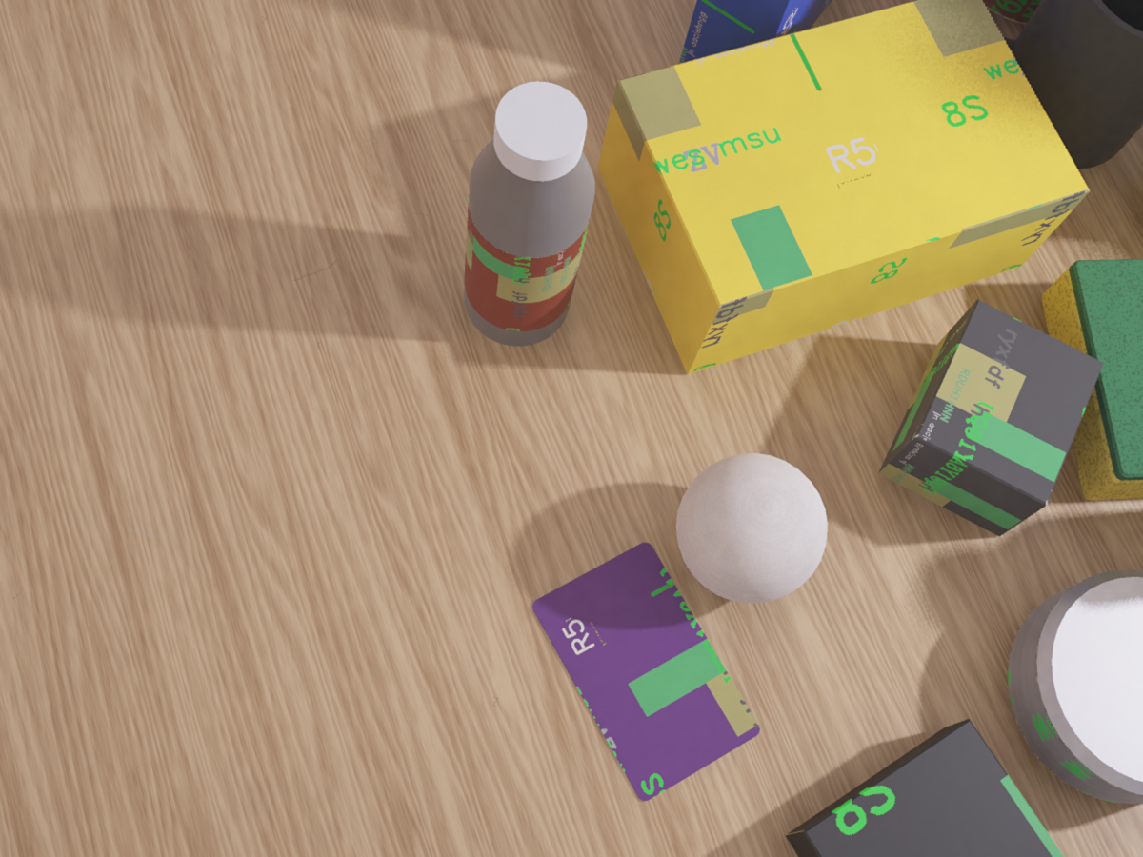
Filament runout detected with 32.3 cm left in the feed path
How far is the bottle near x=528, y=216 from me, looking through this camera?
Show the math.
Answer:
True span ≈ 4.3 cm
Edge pixels: (468, 209), (589, 218)
Apparent span = √((589 - 468)² + (218 - 209)²) = 121 px
Focal length ≈ 1320 px
Depth = focal length × true span / apparent span = 1320 × 4.3 / 121 = 46.9 cm
